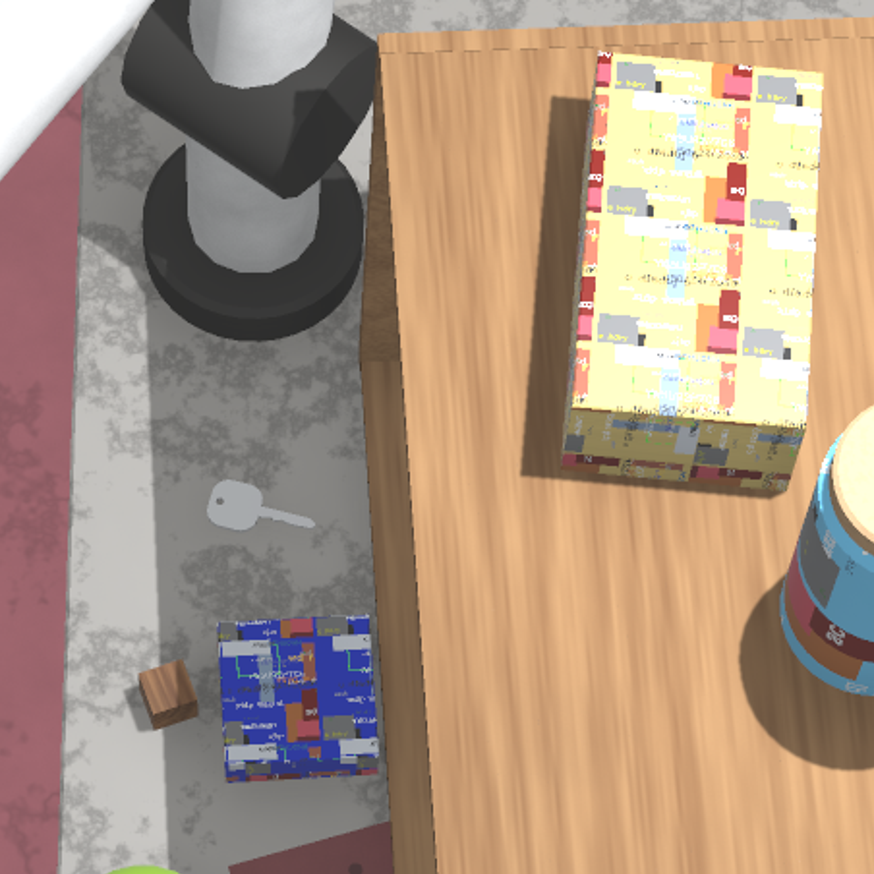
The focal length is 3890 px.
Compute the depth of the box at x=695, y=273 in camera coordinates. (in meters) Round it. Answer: Around 1.6 m.
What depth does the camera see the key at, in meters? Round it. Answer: I'd say 2 m.
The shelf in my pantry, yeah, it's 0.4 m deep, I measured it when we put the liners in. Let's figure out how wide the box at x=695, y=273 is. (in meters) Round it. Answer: Maybe 0.1 m.
